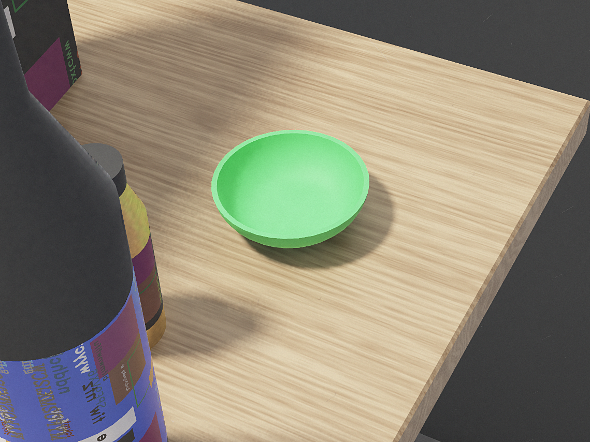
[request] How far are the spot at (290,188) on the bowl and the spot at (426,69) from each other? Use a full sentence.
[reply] The spot at (290,188) on the bowl and the spot at (426,69) are 141 millimetres apart.
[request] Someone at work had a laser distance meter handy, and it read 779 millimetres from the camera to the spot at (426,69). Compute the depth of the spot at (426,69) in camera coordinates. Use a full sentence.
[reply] The distance between the lens and the spot at (426,69) is 779 millimetres.
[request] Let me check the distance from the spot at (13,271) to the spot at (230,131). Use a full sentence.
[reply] Going straight from the spot at (13,271) to the spot at (230,131) covers 352 millimetres.
